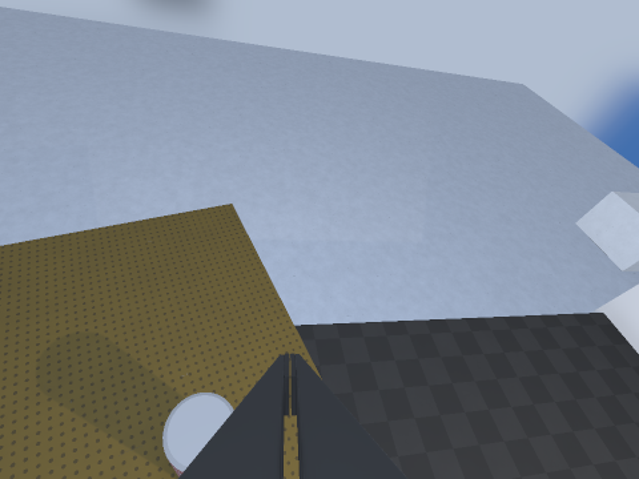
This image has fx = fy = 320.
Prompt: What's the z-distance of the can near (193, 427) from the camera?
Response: 0.286 metres

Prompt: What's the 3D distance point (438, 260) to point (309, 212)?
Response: 0.874 metres

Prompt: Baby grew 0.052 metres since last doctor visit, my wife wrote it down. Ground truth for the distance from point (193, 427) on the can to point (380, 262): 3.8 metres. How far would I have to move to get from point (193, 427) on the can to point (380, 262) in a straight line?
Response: 3.8 metres

